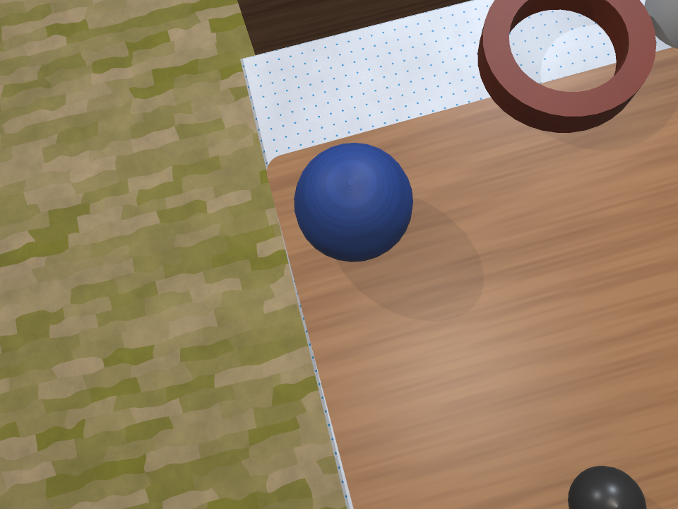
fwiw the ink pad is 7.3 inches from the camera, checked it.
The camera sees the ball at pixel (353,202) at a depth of 14.3 inches.
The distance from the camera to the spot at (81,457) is 49.7 inches.
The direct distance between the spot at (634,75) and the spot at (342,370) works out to 10.3 inches.
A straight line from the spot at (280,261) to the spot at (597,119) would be 37.7 inches long.
